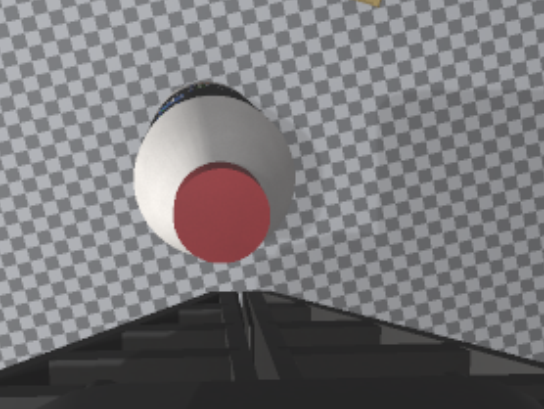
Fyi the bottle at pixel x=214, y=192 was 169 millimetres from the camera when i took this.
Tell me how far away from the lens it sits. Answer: 169 millimetres
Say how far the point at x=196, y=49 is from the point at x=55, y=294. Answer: about 133 millimetres
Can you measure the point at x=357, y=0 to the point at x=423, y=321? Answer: about 156 millimetres
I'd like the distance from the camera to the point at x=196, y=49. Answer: about 312 millimetres
